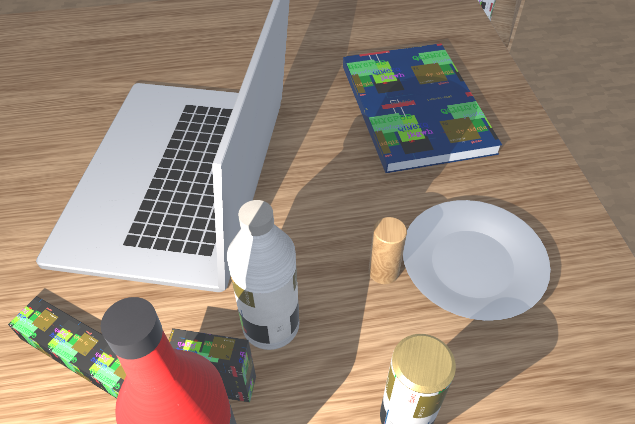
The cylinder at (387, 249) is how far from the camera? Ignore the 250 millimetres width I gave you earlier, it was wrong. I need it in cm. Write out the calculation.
Actual span ≈ 3.5 cm
Edges: (371, 248), (402, 253)
Span in the image = sqrt((402 - 371)^2 + (253 - 248)^2) = 31 px
Focal length ≈ 580 px
Distance from the camera = focal length * actual span / span in the image = 580 * 3.5 / 31 = 65.5 cm
